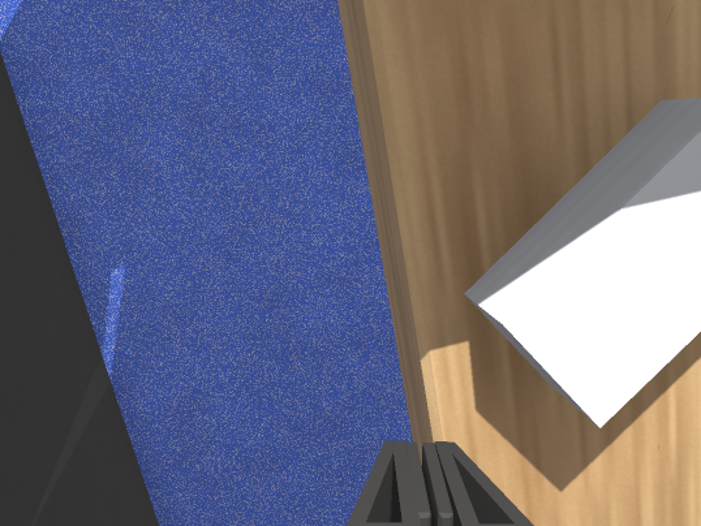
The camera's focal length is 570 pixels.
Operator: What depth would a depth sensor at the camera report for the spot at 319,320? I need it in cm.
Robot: The camera is 87.2 cm from the spot at 319,320.
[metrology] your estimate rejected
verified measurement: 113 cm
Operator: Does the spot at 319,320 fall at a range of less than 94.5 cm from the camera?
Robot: No
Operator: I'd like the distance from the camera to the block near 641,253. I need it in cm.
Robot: 13.8 cm from the camera.
